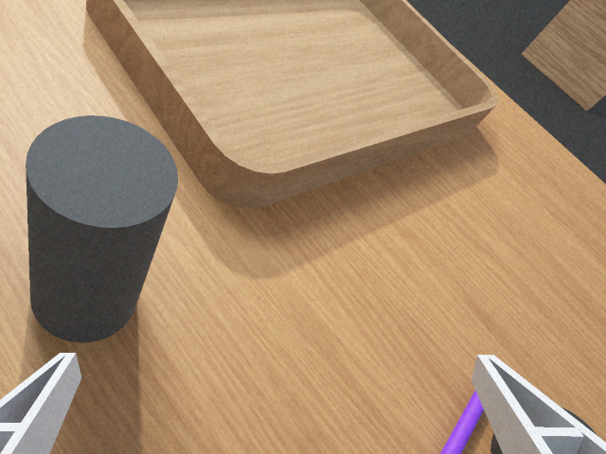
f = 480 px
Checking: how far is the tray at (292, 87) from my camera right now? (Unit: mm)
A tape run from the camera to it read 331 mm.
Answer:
331 mm
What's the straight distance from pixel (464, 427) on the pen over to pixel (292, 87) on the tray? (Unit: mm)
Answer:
229 mm
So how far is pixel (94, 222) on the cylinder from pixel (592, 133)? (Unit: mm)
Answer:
2682 mm
